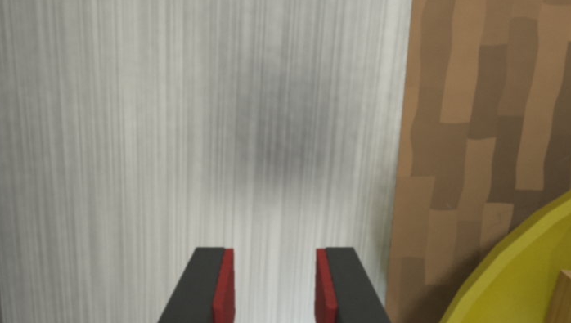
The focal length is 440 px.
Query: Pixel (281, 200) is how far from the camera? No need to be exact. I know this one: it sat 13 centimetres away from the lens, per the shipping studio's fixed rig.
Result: 13 centimetres
